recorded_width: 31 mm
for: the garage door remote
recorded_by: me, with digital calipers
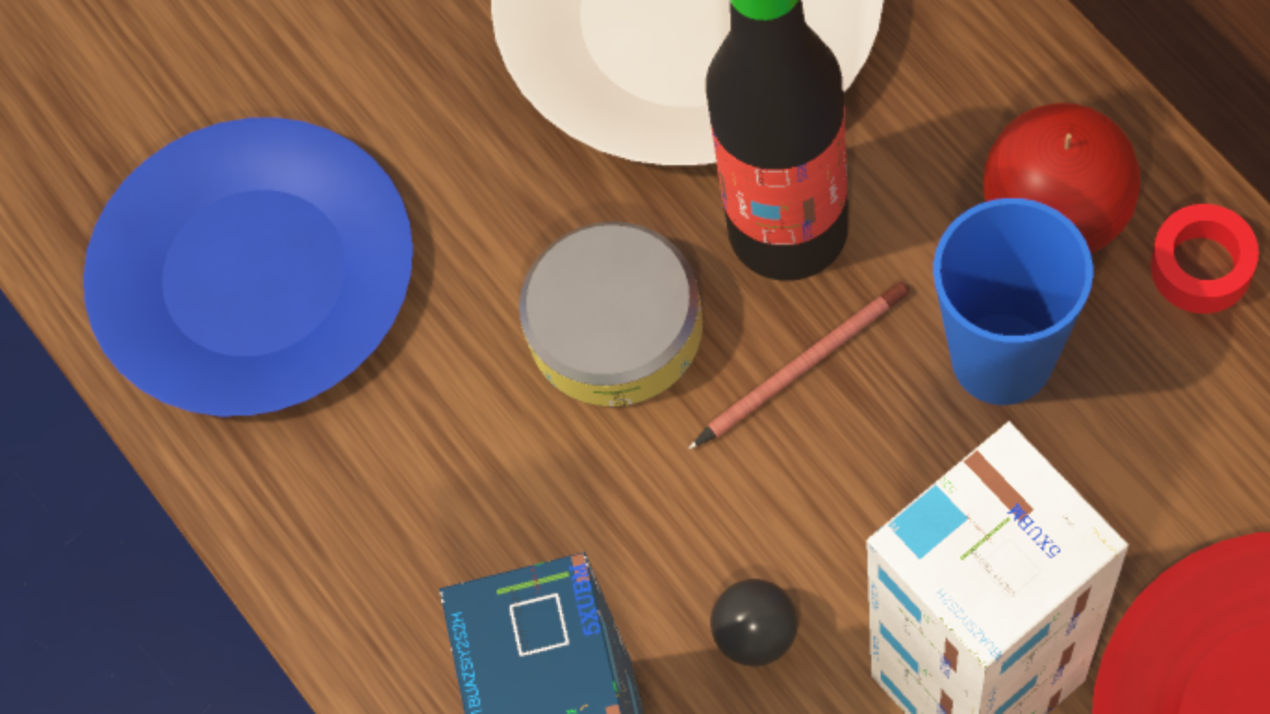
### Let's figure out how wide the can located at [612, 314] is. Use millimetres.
I'd estimate 83 mm.

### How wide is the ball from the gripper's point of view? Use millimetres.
Around 39 mm, I'd say.

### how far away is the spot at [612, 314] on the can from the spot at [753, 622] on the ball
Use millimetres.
About 167 mm, straight-line.

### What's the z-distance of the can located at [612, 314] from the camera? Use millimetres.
I'd estimate 1035 mm.

